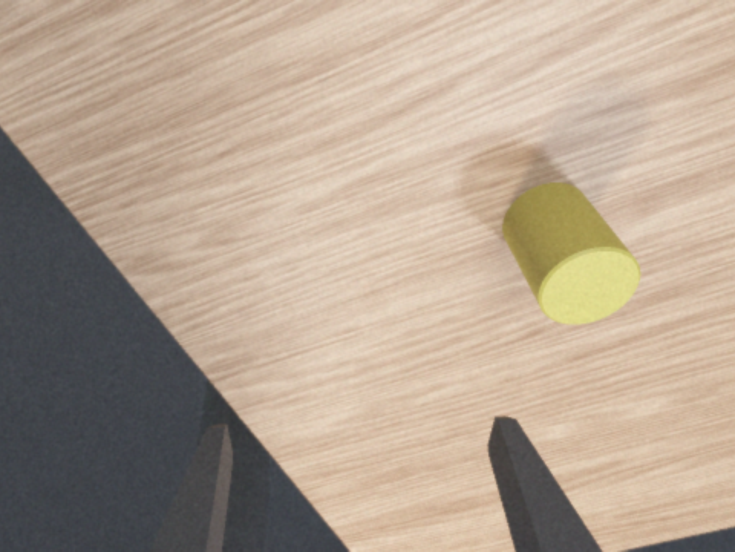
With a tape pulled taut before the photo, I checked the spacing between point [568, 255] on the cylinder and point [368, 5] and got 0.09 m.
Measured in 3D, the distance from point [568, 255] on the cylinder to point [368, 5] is 0.09 m.
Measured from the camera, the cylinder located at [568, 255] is 0.17 m away.
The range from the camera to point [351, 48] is 0.16 m.
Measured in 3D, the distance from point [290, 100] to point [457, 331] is 0.12 m.
